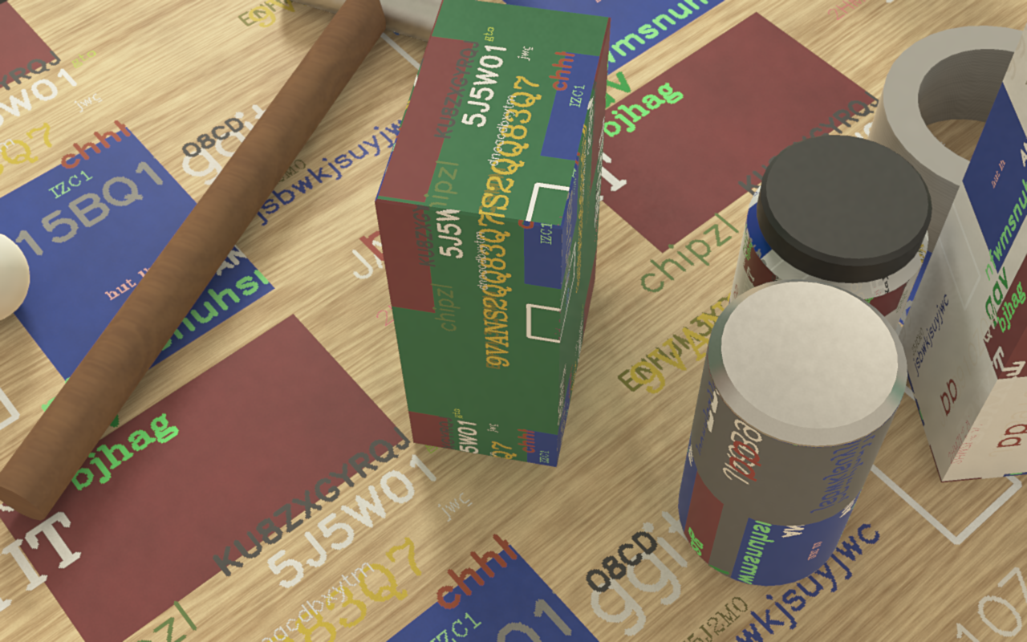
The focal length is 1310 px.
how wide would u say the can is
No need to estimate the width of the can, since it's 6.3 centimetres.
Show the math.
Physical span ~ 6.3 cm (your figure)
So the width is 6.3 cm.
